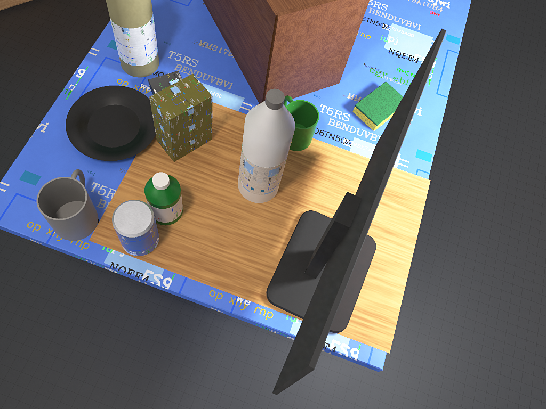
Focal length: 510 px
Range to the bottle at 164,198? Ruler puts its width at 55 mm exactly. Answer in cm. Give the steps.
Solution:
True size = 5.5 cm, as given
Edge pixels: (147, 202), (181, 194)
Size in the image = sqrt((181 - 147)^2 + (202 - 194)^2) = 35 px
Distance = focal length * true size / size in the image = 510 * 5.5 / 35 = 80.1 cm
